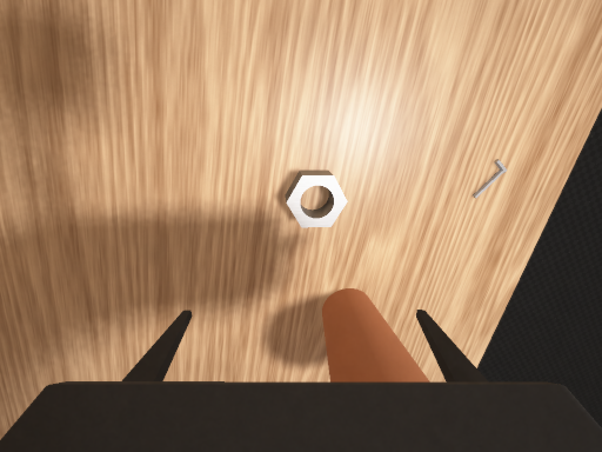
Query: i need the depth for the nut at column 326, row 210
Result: 224 millimeters
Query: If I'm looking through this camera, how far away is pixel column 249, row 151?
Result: 214 millimeters
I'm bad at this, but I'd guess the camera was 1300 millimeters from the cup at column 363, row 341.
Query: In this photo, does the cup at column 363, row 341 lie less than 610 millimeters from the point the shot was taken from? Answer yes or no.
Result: yes
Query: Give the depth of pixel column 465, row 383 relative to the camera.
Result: 75 millimeters
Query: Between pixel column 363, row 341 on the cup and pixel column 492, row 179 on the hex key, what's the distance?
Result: 166 millimeters
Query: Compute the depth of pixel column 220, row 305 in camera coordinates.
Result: 258 millimeters
